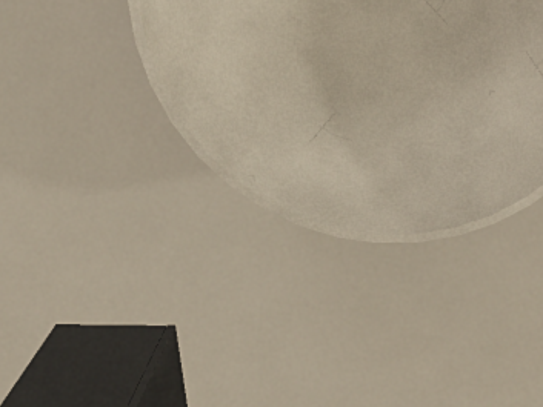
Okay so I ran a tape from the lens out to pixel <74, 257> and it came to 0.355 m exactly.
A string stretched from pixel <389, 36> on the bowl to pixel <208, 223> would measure 0.1 m.
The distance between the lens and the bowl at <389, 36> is 0.291 m.
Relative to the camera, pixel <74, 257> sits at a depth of 0.355 m.
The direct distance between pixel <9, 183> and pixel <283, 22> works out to 0.123 m.
